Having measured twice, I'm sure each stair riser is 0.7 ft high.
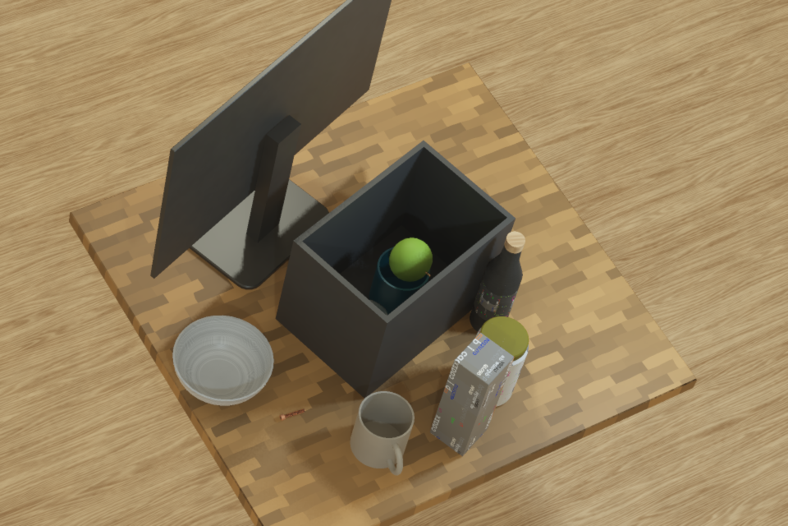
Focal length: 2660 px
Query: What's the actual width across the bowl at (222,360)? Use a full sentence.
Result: Measured across, the bowl at (222,360) comes to 0.5 ft.
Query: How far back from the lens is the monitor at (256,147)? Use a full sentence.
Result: The depth of the monitor at (256,147) is 13.5 ft.
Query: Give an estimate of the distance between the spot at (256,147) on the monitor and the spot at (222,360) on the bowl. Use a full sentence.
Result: The distance from the spot at (256,147) on the monitor to the spot at (222,360) on the bowl is 1.1 ft.
